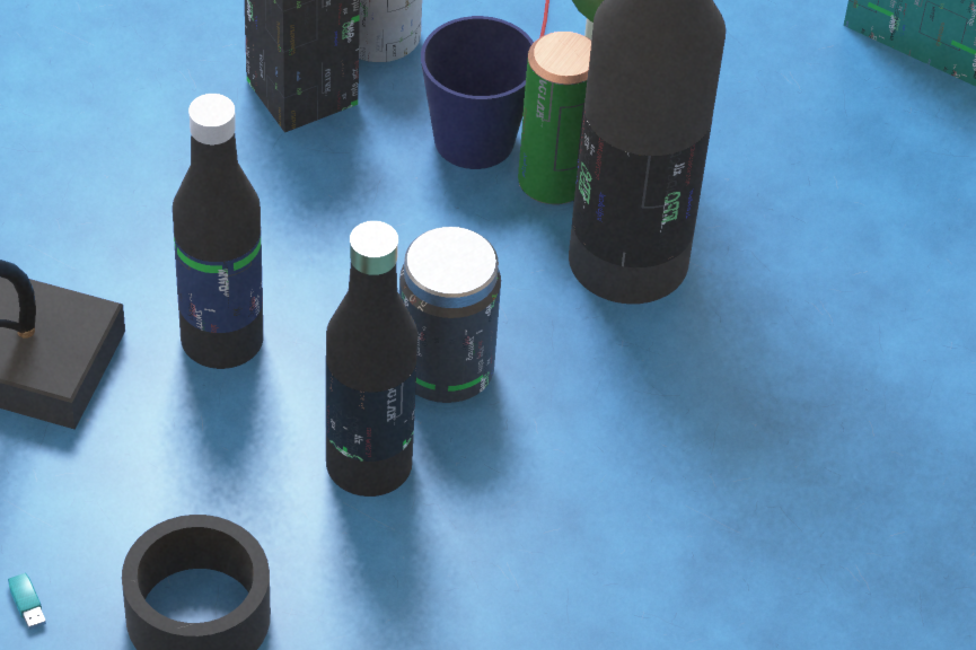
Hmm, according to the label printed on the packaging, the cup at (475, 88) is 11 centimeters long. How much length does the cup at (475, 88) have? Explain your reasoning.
Physical size = 11.0 cm (as stated)
No estimate is needed, so the answer is 11.0 cm.
